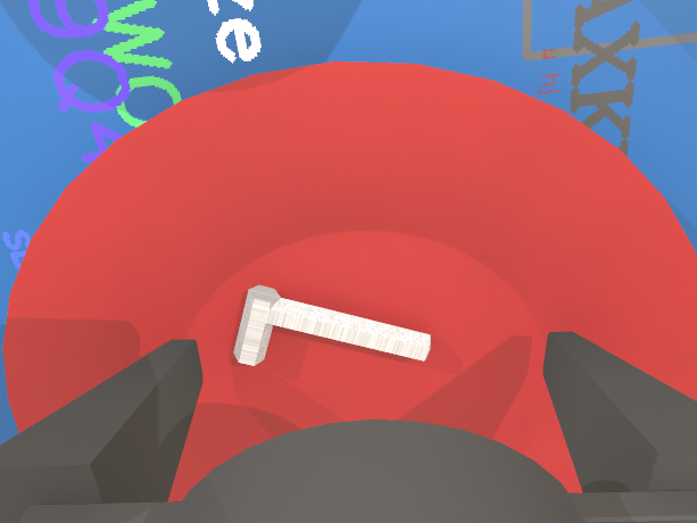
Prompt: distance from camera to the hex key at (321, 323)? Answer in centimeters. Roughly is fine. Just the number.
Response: 15

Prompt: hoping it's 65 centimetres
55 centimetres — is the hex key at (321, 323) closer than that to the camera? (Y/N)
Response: Y

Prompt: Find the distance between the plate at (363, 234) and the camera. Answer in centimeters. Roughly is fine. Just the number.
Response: 14

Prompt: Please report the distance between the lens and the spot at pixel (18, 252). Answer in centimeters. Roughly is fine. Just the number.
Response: 15

